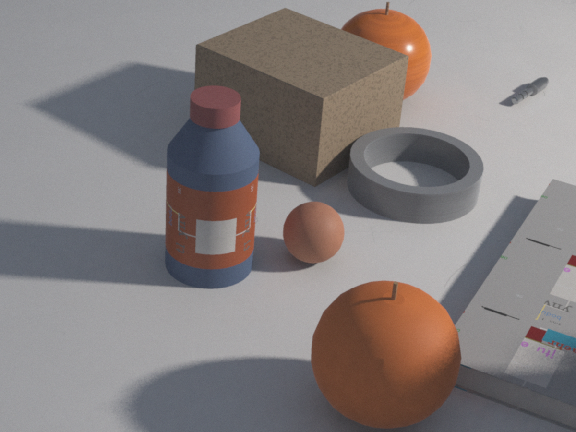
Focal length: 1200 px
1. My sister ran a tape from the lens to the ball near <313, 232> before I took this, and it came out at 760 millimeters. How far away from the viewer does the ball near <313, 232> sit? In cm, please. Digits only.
76
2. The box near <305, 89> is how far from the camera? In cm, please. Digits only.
83.8
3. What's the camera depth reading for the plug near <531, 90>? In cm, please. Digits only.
100.8
